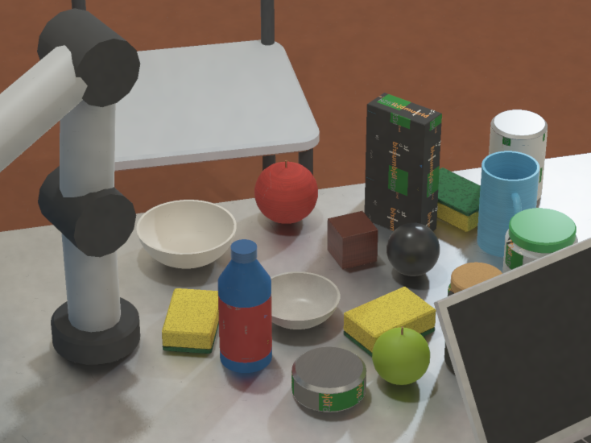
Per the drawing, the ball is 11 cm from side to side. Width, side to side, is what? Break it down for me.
Actual span = 11.0 cm (your figure)
So the width is 11.0 cm.
